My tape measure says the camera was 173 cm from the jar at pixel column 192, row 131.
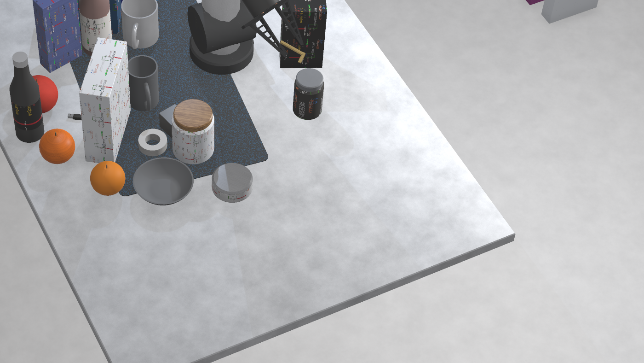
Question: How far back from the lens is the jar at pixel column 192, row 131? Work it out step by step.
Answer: Distance from the camera ≈ 173.0 cm, as given
So the depth is 173.0 cm.
